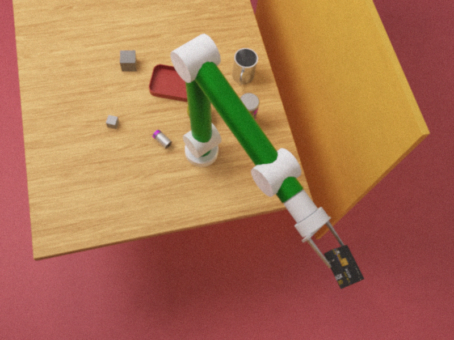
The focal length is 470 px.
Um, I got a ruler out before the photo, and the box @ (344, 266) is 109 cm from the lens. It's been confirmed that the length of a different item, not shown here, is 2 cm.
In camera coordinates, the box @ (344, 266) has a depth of 109 cm.
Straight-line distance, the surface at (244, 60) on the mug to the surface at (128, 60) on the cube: 41 cm.
